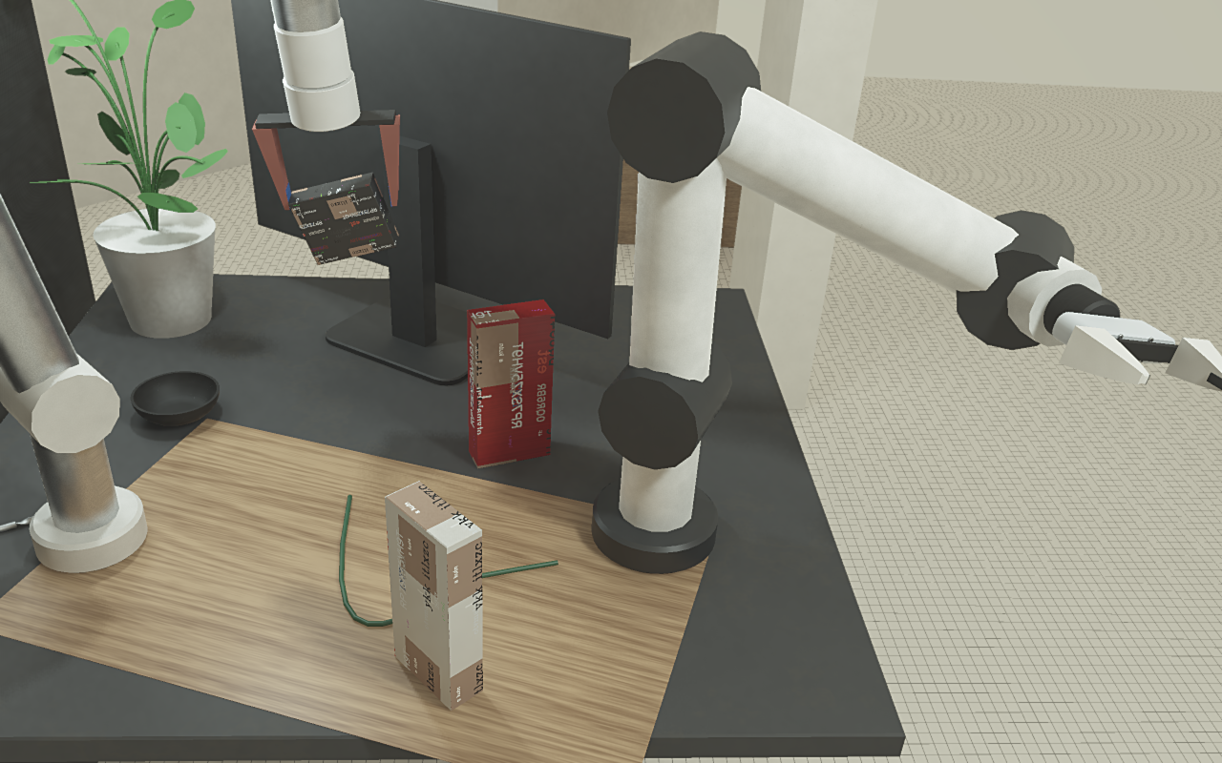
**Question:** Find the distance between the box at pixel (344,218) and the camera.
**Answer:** 111.1 cm

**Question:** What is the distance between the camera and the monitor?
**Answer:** 127.9 cm

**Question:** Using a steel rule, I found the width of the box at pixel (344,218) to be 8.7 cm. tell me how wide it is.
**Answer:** 8.7 cm

